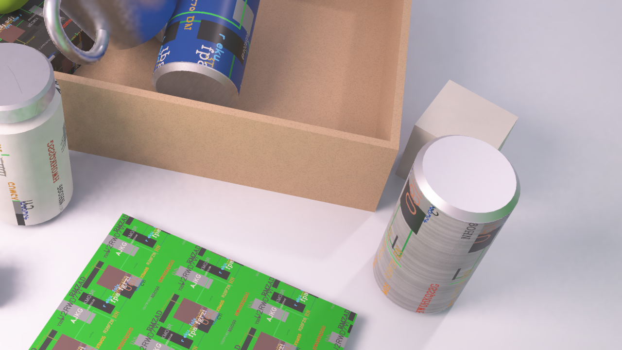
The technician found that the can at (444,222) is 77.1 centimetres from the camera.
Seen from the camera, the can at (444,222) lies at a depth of 77.1 centimetres.
